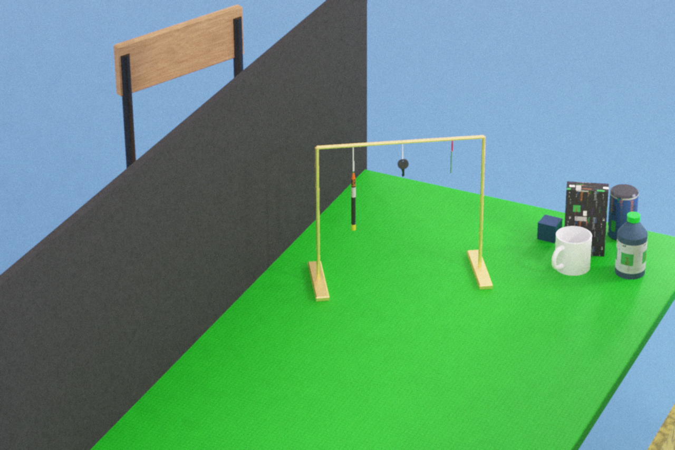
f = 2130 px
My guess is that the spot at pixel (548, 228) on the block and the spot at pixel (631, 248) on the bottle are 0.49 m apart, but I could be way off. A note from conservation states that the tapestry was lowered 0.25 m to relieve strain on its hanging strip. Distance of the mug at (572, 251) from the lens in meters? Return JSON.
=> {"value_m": 4.81}
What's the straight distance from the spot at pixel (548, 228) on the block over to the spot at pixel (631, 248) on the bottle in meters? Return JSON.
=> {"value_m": 0.25}
